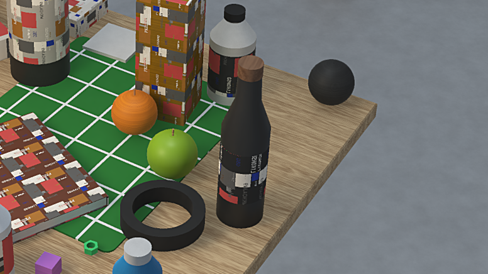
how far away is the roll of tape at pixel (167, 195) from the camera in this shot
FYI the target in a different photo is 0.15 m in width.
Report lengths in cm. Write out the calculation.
Actual size ≈ 10.4 cm
Edge pixels: (120, 215), (205, 215)
Size in the image = 205 − 120 = 85 px
Focal length ≈ 1140 px
Depth = focal length × actual size ÷ size in the image = 1140 × 10.4 ÷ 85 = 139.5 cm
